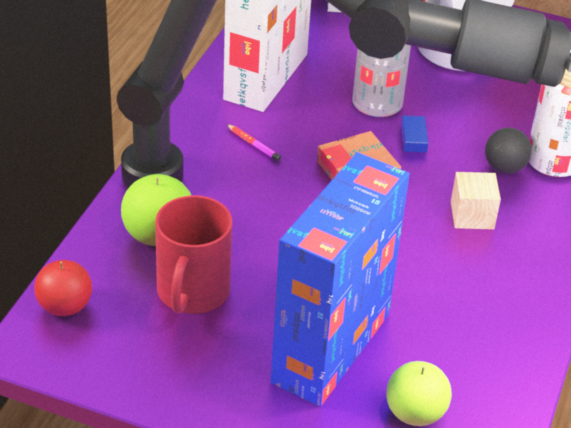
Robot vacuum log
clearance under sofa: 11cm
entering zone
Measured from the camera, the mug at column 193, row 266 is 139cm away.
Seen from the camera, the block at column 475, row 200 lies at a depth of 153cm.
